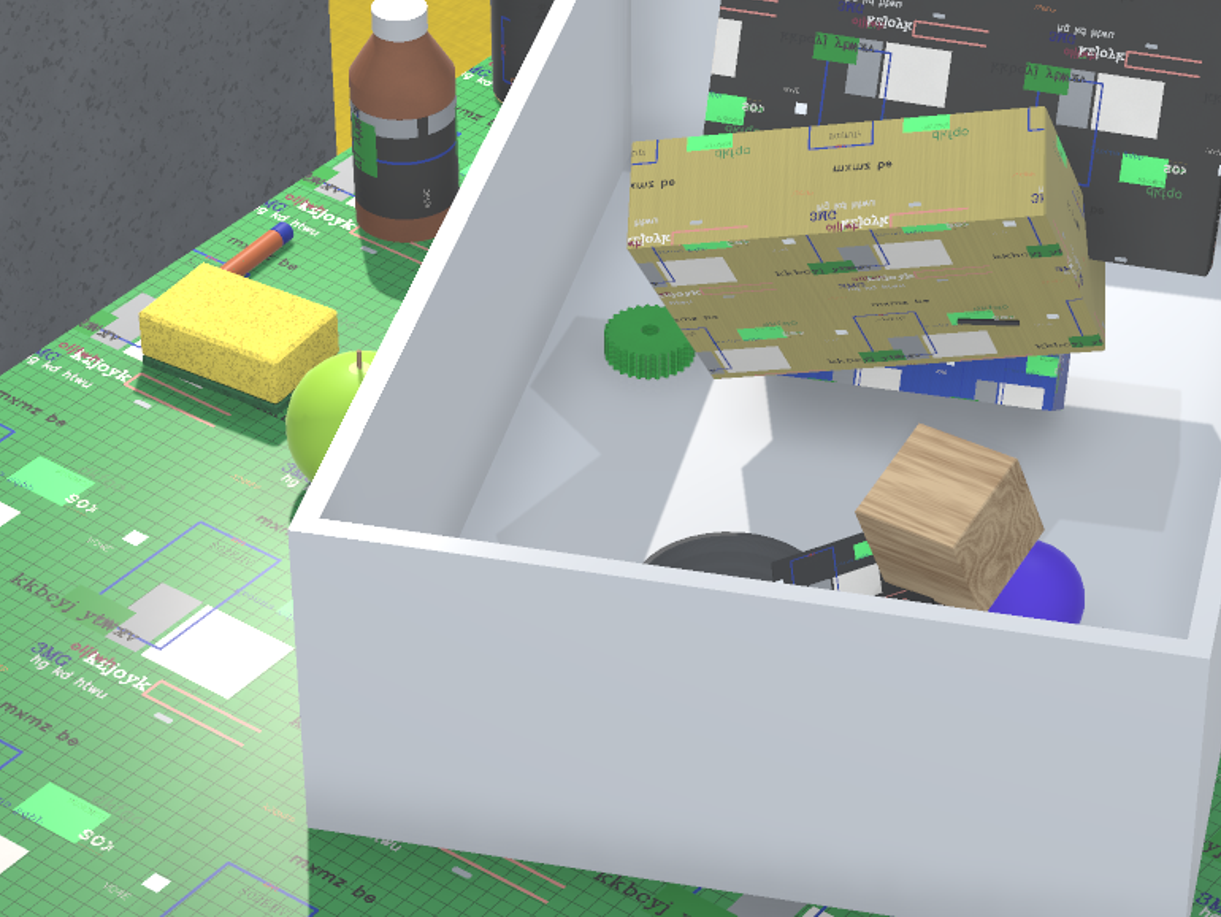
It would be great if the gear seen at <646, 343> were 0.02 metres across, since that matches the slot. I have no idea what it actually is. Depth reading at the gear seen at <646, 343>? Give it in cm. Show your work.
Physical span ~ 4.4 cm
Opposite edges: (604, 342), (688, 342)
Apparent span = 688 - 604 = 84 px
Focal length ~ 4180 px
Depth = focal length * physical span / apparent span = 4180 * 4.4 / 84 = 219.0 cm
